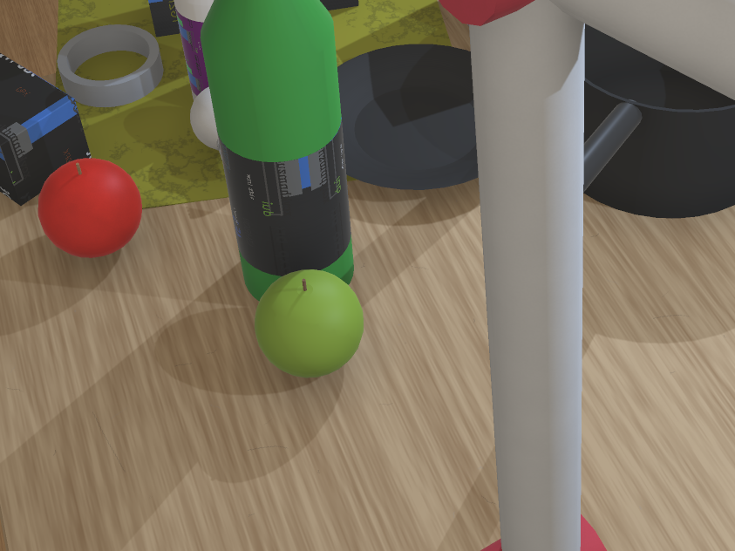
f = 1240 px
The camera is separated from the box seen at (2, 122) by 1024 mm.
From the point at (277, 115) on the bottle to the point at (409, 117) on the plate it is 304 mm.
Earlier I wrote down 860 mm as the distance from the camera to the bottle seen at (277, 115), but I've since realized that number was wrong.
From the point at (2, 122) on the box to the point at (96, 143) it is 100 mm.
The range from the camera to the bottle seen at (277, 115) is 817 mm.
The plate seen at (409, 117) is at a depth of 1103 mm.
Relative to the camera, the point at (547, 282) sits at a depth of 514 mm.
